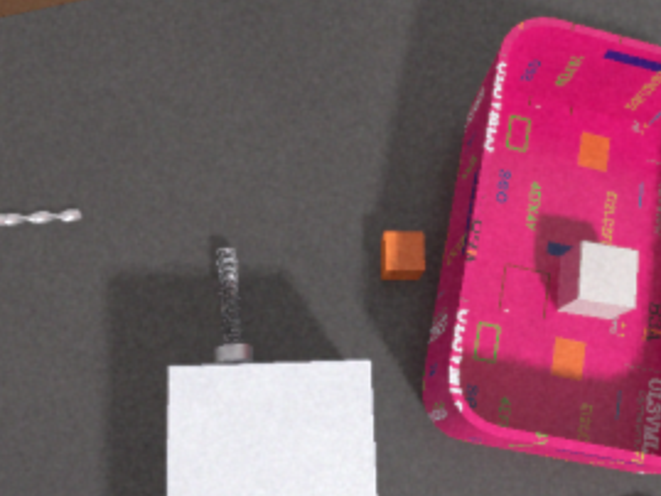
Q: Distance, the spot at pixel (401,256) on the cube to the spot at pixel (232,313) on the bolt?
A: 111 mm.
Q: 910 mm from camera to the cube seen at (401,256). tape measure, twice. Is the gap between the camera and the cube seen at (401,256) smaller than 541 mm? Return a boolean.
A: False
